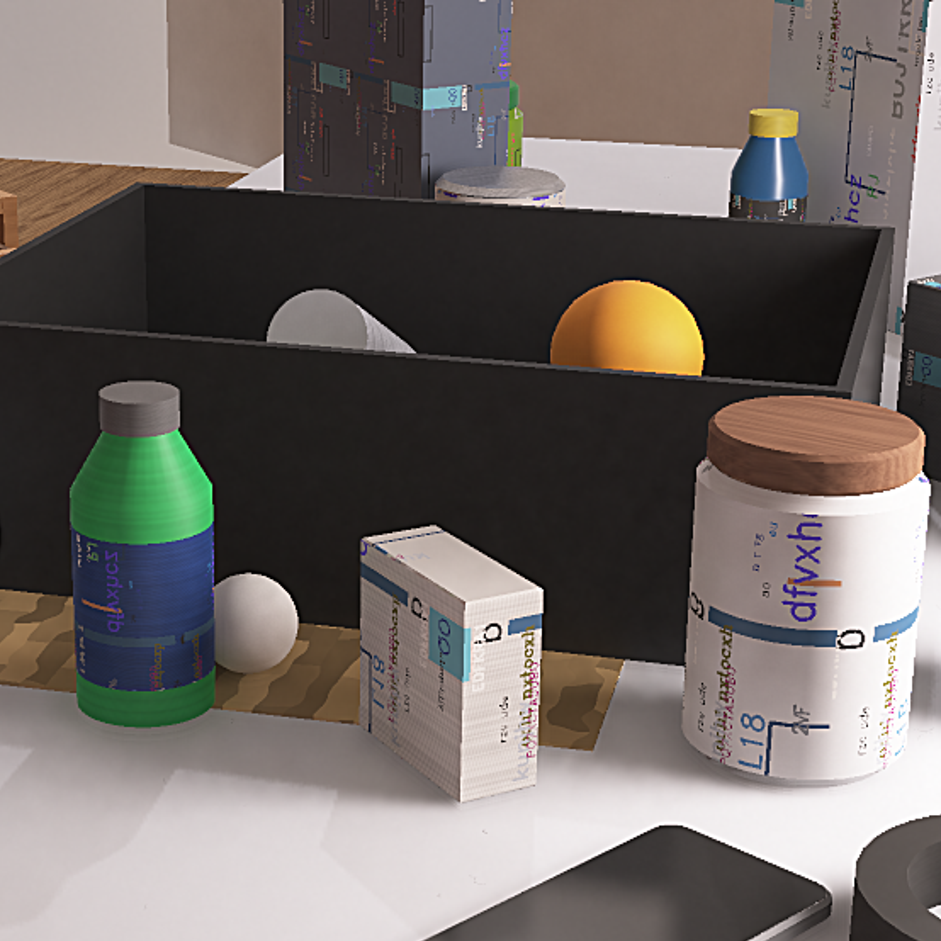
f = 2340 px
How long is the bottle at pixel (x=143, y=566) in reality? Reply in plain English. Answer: Approximately 5.1 inches.
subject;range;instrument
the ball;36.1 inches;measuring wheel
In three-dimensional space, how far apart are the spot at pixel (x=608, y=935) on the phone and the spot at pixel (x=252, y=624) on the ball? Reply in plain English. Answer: Straight line: 9.3 inches.
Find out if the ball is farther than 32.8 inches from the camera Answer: yes
